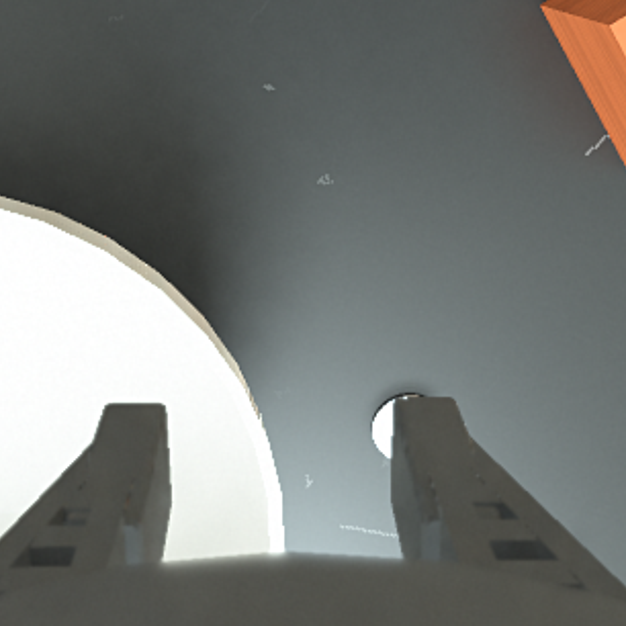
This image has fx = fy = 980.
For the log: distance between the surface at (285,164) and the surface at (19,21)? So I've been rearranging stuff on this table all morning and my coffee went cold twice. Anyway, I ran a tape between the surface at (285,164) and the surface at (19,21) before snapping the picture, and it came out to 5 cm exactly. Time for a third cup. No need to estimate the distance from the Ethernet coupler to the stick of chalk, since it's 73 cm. 5 cm
